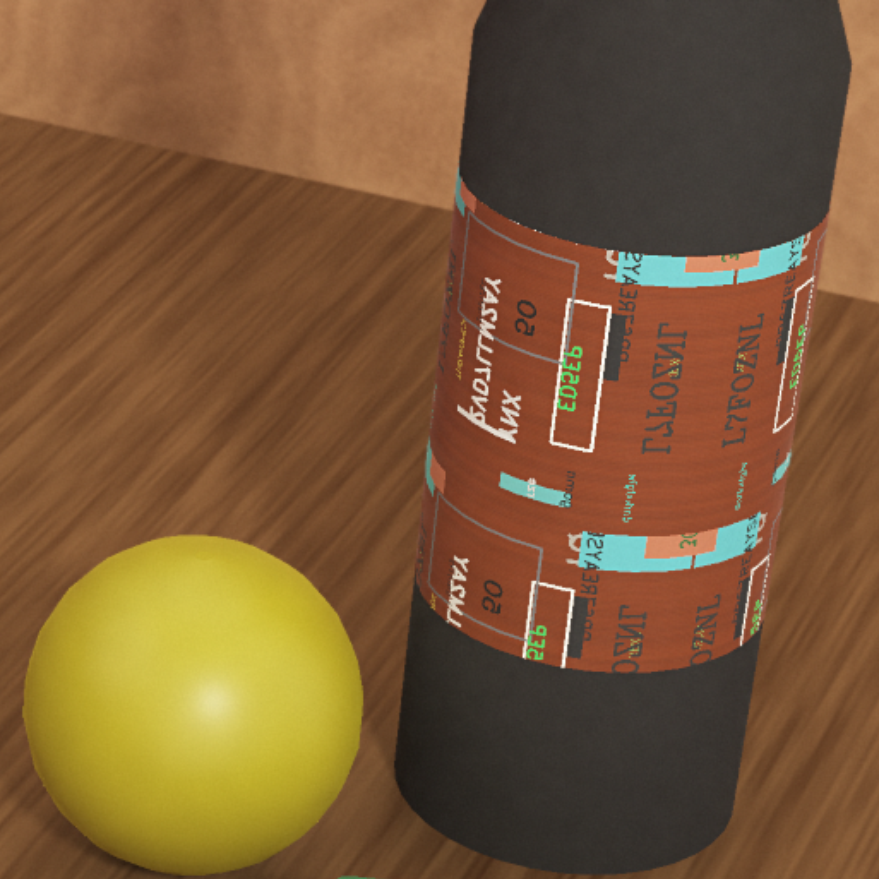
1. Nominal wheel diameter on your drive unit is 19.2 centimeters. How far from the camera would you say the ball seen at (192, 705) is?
Depth: 61.8 centimeters.
